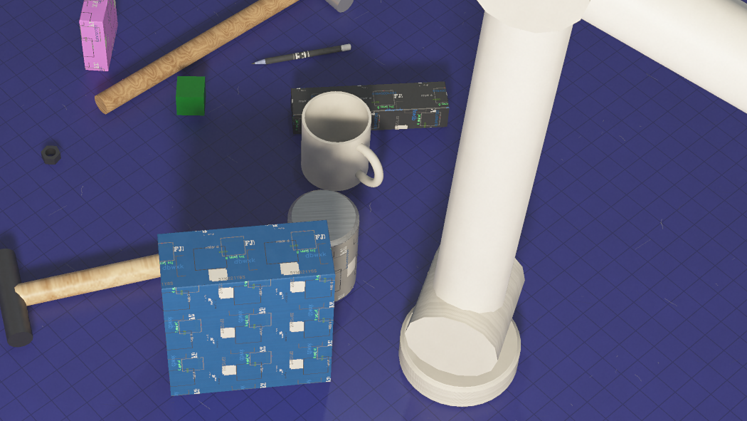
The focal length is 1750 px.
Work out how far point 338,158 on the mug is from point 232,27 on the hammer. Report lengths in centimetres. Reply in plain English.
As the crow flies, point 338,158 on the mug to point 232,27 on the hammer is 26cm.

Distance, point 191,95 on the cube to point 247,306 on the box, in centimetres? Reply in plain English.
Measured point to point, point 191,95 on the cube and point 247,306 on the box are 40cm apart.

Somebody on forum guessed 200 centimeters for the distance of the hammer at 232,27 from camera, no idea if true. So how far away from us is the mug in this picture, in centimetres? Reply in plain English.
The depth at the mug is 191cm.

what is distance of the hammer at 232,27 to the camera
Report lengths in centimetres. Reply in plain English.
The camera sees the hammer at 232,27 at a depth of 208cm.

